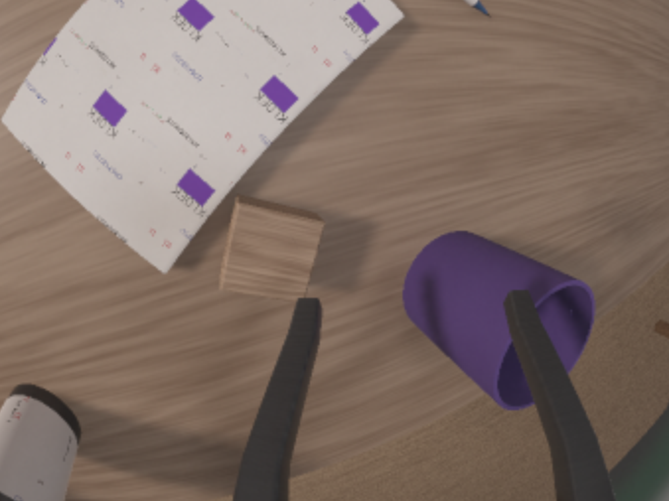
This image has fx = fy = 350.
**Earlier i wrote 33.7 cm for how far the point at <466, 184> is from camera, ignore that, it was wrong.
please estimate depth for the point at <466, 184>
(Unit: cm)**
The z-distance from the camera to the point at <466, 184> is 24.3 cm.

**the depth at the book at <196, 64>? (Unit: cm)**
The depth at the book at <196, 64> is 16 cm.

